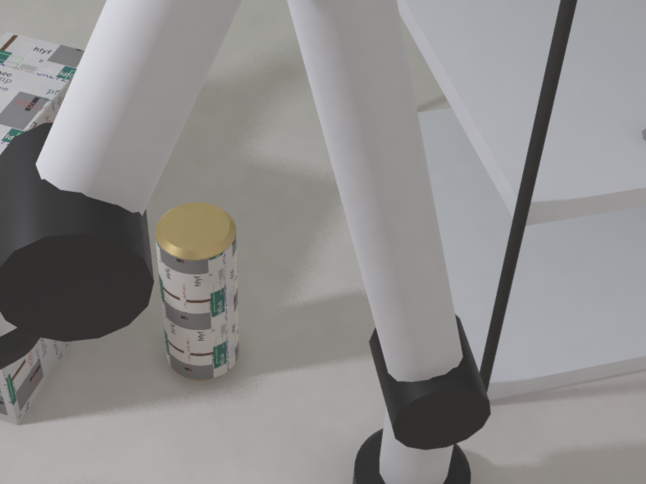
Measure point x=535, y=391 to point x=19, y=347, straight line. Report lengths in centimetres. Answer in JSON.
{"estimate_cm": 44.9}
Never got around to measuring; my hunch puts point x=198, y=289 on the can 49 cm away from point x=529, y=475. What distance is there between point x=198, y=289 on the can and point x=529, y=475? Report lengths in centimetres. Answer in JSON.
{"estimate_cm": 25.8}
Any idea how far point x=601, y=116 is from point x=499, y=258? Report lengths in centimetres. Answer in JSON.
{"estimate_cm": 18.5}
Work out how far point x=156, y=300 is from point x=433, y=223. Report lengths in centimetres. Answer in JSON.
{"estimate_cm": 37}
